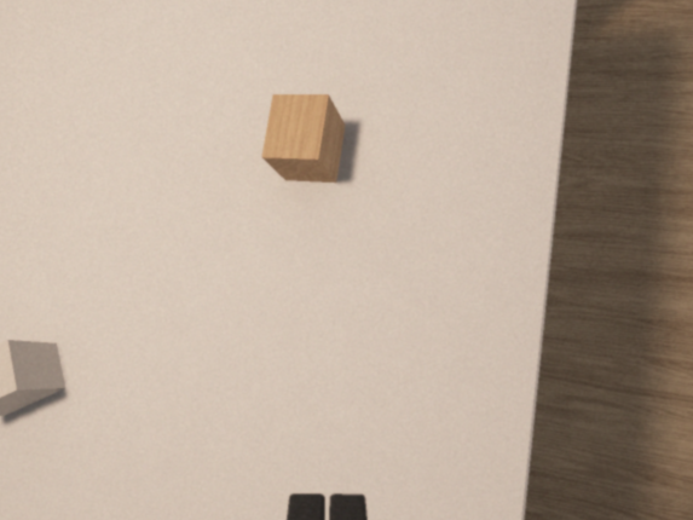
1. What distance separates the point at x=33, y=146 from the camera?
556 mm
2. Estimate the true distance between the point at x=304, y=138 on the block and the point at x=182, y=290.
183 mm
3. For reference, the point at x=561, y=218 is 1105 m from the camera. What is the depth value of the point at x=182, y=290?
472 mm
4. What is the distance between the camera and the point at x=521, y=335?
390 mm
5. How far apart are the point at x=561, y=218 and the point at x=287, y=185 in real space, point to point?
820 mm
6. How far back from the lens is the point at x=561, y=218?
That 1105 m doesn't fit this picture. I'd estimate 1105 mm.
